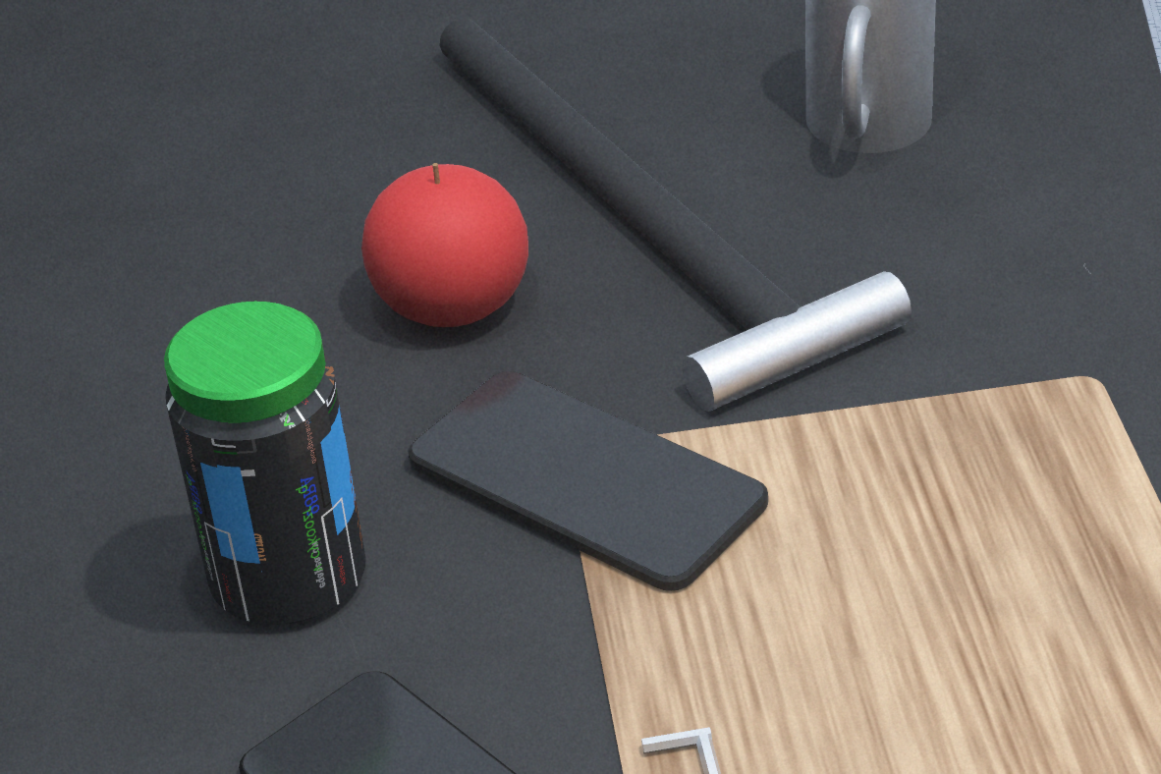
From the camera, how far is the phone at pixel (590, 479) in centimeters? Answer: Roughly 103 centimeters
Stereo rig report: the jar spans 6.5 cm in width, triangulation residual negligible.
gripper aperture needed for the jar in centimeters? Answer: 6.5 centimeters
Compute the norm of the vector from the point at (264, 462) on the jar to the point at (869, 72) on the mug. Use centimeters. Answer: Roughly 42.6 centimeters
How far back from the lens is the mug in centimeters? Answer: Roughly 120.4 centimeters
